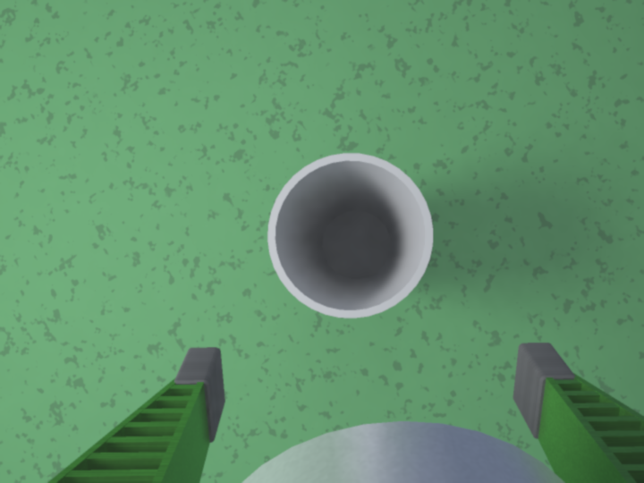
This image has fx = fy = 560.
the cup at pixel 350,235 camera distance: 0.33 meters
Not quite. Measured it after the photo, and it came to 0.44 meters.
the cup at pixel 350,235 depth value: 0.44 meters
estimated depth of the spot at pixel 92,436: 0.46 meters
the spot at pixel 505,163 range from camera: 0.44 meters
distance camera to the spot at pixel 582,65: 0.44 meters
